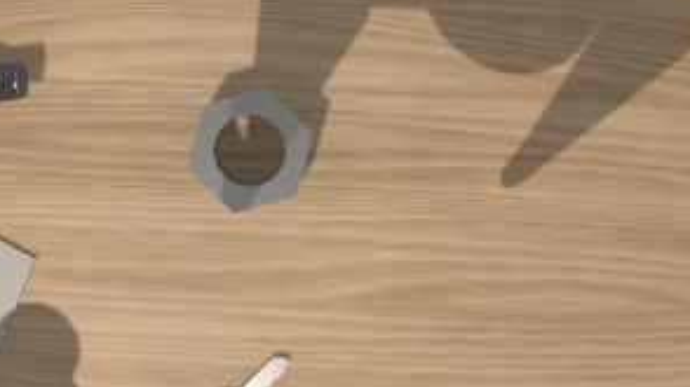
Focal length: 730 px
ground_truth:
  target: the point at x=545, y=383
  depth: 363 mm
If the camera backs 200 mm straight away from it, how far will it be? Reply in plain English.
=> That would be 563 mm.
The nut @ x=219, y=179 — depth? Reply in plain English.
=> The camera is separated from the nut @ x=219, y=179 by 309 mm.
